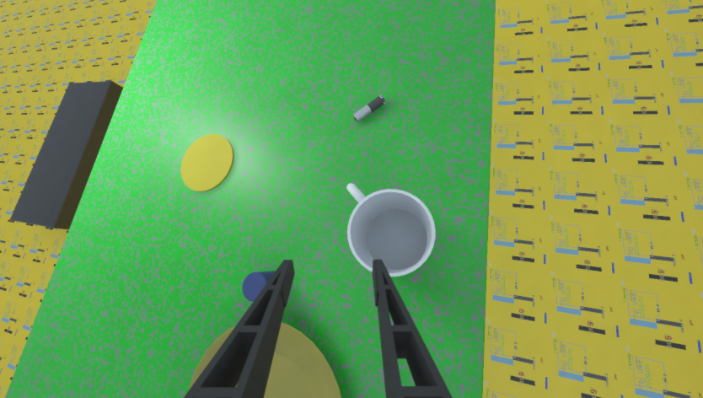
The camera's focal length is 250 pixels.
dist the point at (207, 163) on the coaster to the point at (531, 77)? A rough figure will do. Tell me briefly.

Estimated: 132cm.

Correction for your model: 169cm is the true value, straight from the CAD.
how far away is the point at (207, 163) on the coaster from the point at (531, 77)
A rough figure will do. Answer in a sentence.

I'll go with the given 169cm.

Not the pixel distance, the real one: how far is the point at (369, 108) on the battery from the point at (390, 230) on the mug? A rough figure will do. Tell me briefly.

Straight line: 23cm.

